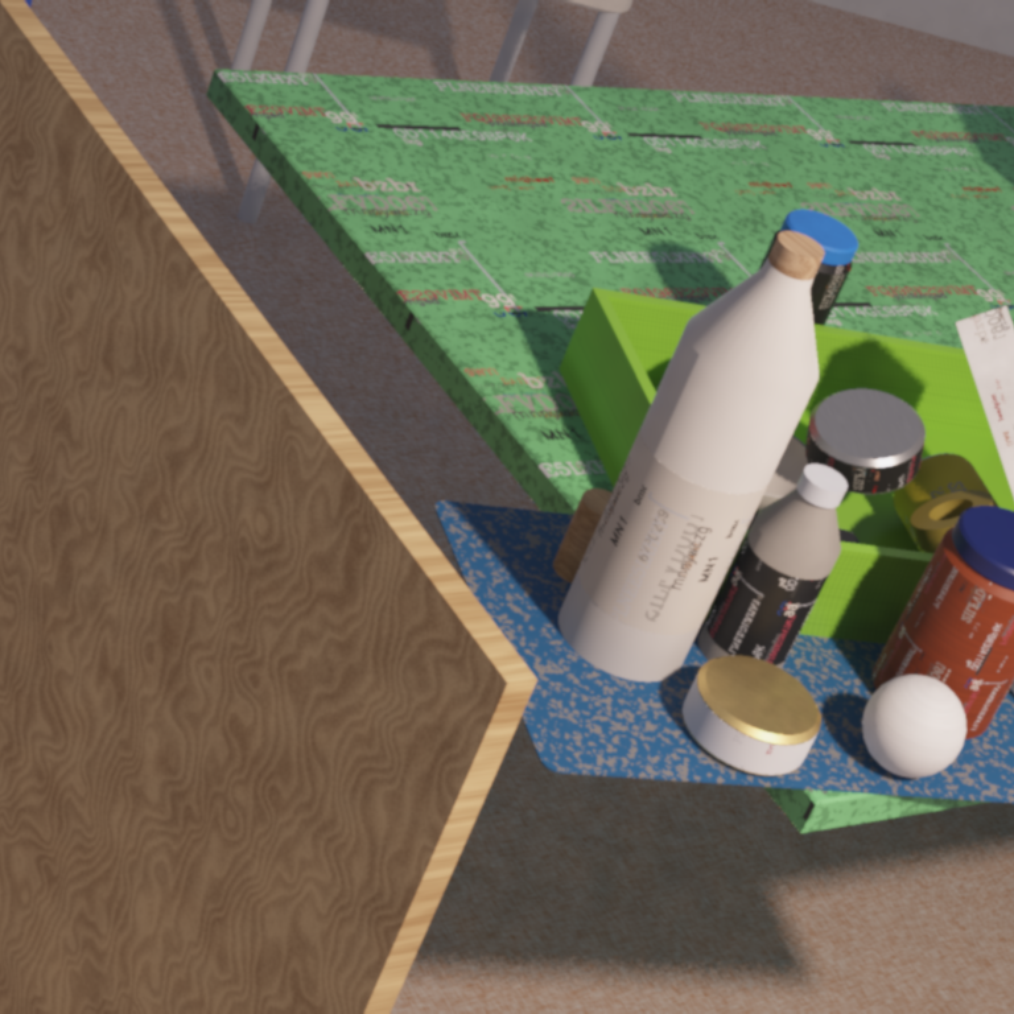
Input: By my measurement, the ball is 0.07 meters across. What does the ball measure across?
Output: 0.07 meters
